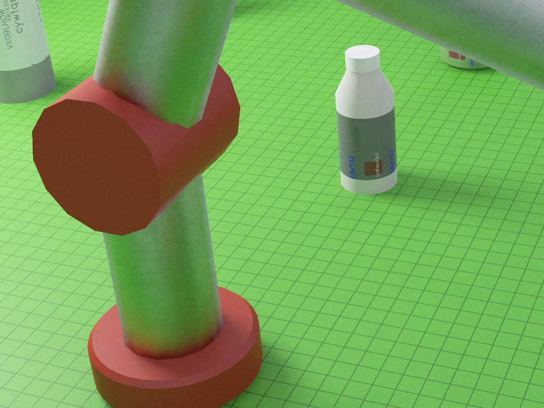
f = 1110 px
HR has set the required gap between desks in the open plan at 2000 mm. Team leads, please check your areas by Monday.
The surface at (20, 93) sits 1241 mm from the camera.
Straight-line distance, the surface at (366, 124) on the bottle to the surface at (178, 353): 304 mm.
